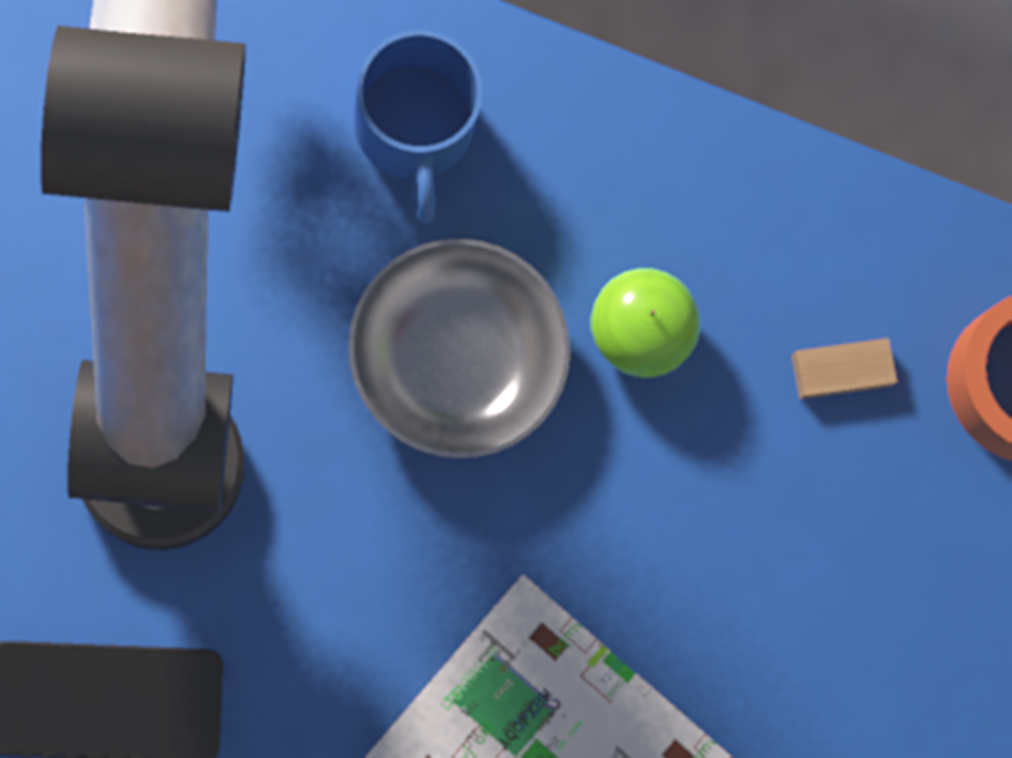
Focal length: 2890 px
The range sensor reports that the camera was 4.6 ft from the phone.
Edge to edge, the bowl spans 0.4 ft.
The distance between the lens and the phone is 4.6 ft.
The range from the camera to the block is 4.7 ft.
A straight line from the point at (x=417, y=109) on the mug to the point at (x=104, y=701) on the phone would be 1.1 ft long.
